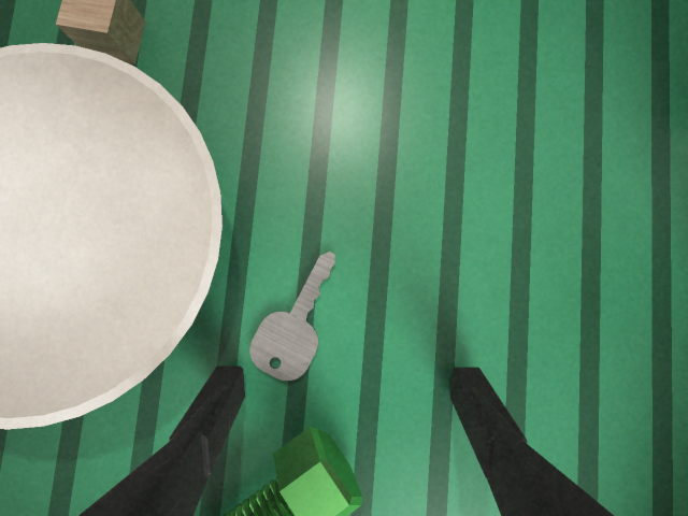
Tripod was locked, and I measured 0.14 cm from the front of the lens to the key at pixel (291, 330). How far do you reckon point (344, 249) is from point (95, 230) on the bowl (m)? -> Around 0.09 m
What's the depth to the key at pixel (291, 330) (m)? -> It looks closer to 0.139 m, so I'd double-check that 0.14 cm.
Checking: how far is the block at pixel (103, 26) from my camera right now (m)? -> Around 0.136 m
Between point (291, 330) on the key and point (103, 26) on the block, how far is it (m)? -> Around 0.123 m
